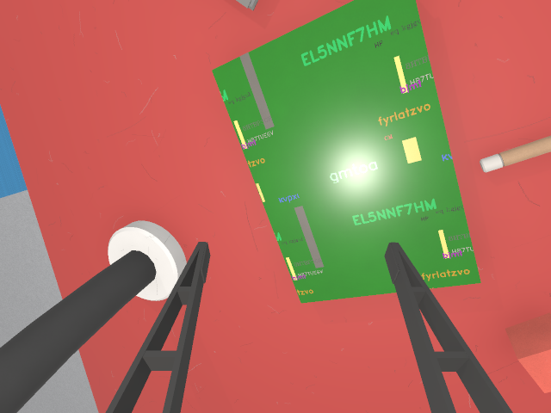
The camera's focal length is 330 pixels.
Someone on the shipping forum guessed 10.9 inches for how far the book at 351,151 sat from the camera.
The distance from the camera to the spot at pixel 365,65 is 8.6 inches.
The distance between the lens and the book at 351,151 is 9.5 inches.
